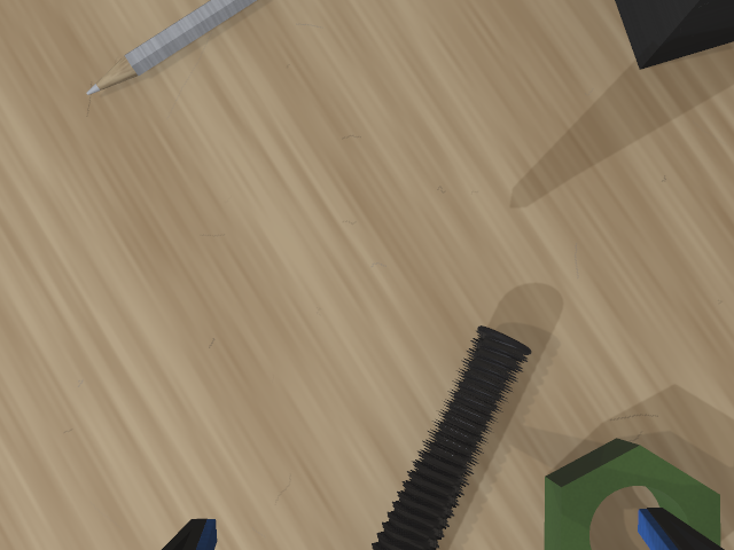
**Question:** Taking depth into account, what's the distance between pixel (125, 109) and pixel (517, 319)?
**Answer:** Straight line: 129 mm.

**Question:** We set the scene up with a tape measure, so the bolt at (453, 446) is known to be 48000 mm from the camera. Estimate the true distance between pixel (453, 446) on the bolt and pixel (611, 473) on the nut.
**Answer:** 39 mm or so.

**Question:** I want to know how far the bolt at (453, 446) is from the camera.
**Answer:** About 202 mm, going by the photo. Is 48000 mm a typo?

